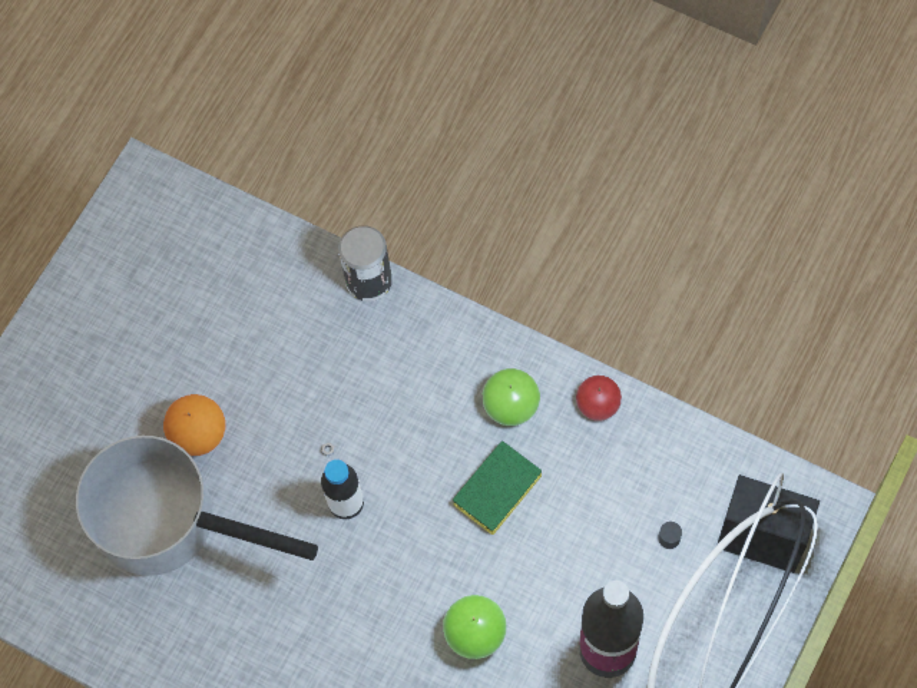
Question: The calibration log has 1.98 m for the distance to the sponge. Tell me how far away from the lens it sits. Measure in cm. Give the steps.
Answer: Distance from the camera ≈ 198.0 cm (from the question)
No estimate is needed, so the answer is 198.0 cm.
